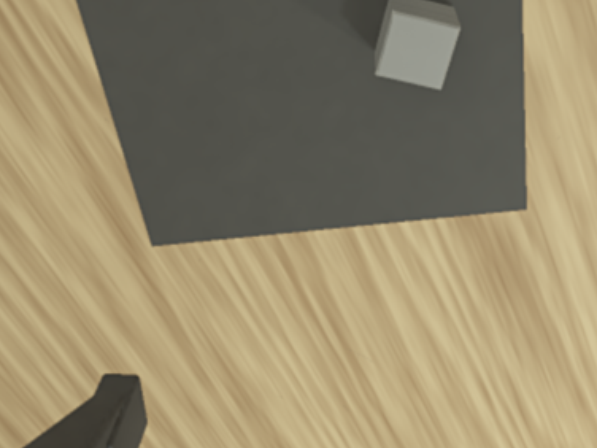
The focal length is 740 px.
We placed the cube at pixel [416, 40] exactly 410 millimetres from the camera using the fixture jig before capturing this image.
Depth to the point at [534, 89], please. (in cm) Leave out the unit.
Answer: 46.4
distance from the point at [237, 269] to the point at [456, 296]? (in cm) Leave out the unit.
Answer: 16.7
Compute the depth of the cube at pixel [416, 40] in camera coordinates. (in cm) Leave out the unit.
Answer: 41
